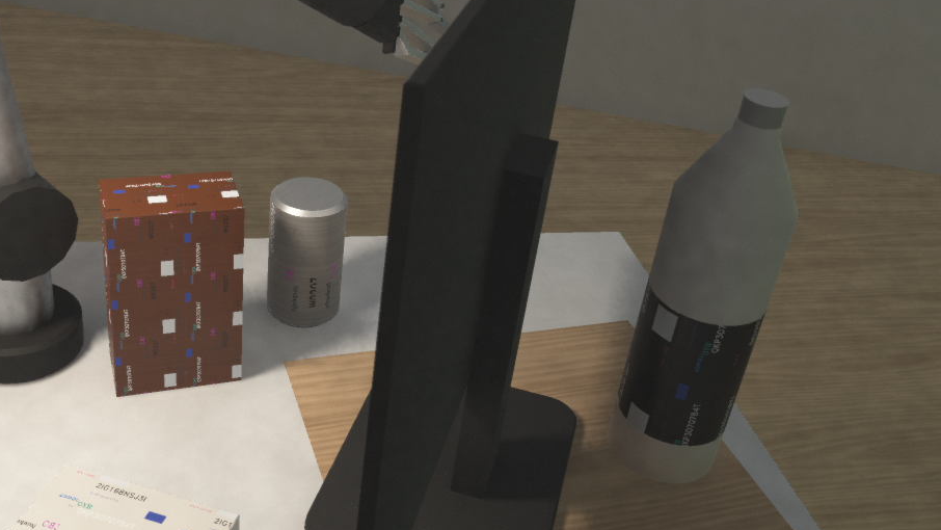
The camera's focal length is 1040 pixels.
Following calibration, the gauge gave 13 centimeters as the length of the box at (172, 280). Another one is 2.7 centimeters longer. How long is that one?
15.7 centimeters
